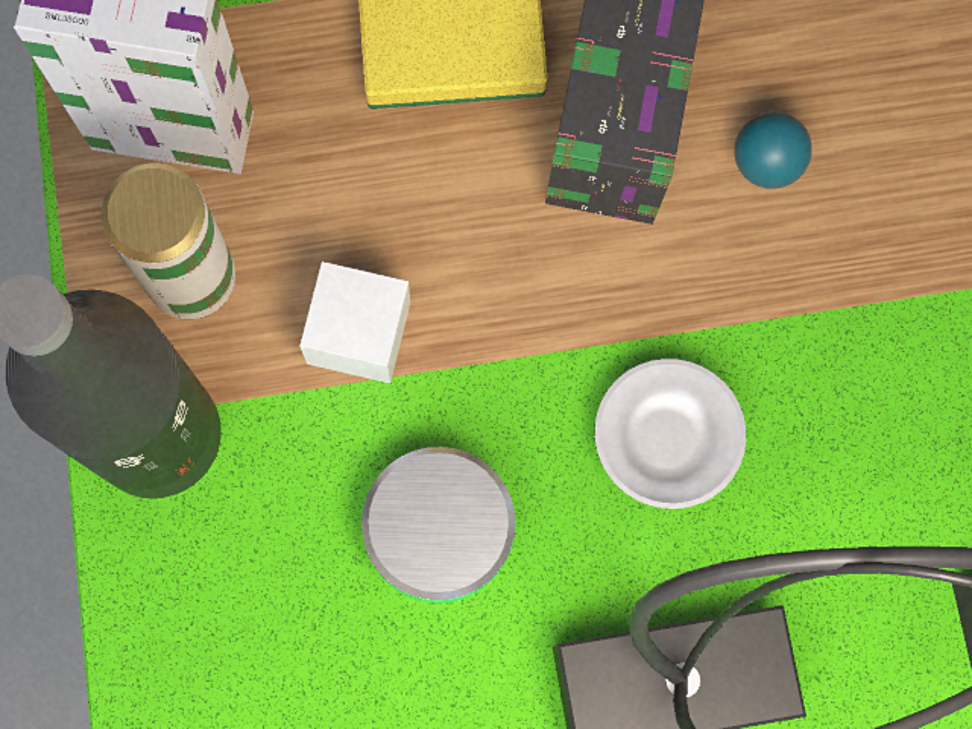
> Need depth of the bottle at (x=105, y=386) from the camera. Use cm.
about 74.8 centimetres
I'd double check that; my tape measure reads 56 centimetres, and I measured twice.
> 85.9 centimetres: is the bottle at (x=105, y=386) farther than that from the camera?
no
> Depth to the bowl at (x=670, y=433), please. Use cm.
about 72.4 centimetres
